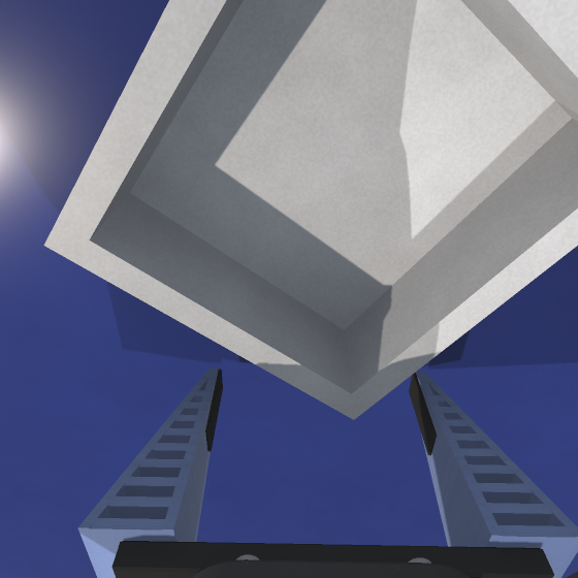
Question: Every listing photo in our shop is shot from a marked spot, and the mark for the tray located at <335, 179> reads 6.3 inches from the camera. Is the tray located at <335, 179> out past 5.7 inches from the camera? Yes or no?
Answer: Yes.

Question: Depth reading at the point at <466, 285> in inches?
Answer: 5.7 inches.

